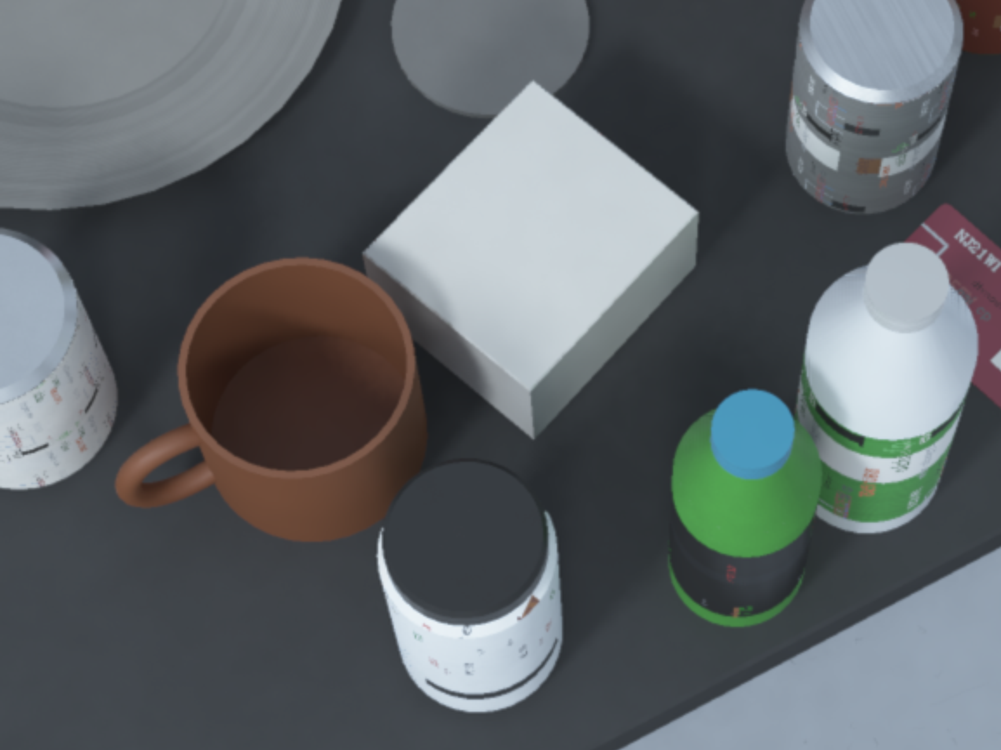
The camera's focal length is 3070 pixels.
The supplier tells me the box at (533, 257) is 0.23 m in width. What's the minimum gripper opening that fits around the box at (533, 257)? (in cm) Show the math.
Physical span = 23.0 cm (your figure)
There's nothing to calculate: the width is 23.0 cm.
